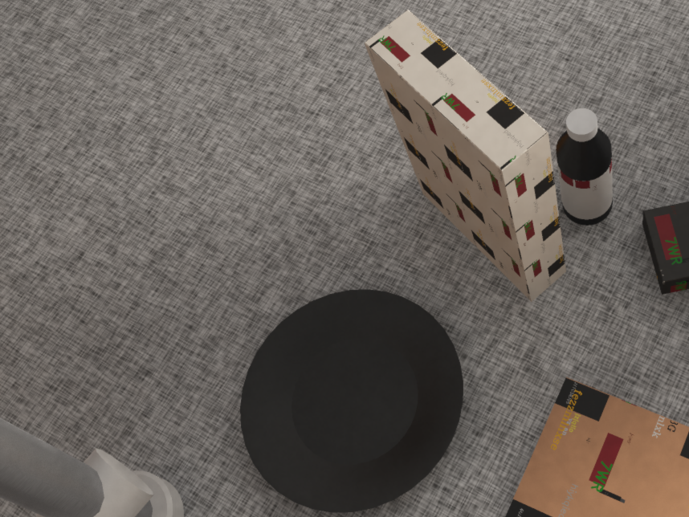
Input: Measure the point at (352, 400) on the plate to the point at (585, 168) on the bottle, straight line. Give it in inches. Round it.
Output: 13
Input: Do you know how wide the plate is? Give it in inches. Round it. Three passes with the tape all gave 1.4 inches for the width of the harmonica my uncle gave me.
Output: 9
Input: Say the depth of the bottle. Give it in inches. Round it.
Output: 37
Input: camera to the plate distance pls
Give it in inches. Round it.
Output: 39
